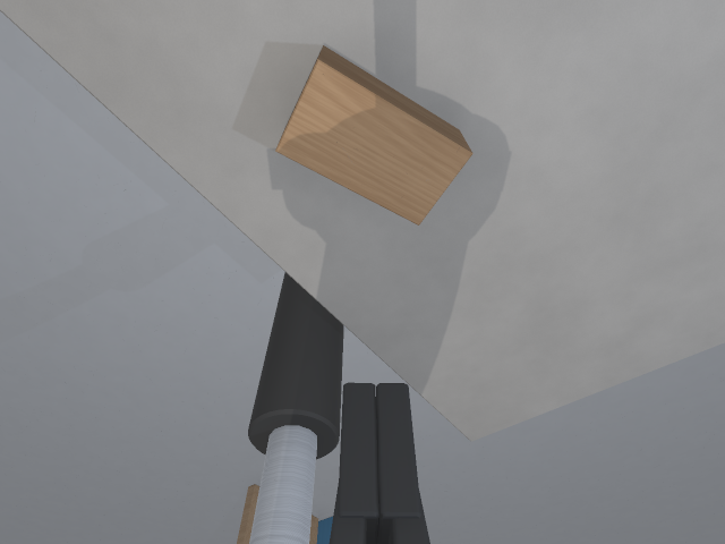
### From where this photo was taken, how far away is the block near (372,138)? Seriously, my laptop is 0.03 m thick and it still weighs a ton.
0.219 m

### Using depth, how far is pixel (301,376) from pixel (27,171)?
1.087 m

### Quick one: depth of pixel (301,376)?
0.424 m

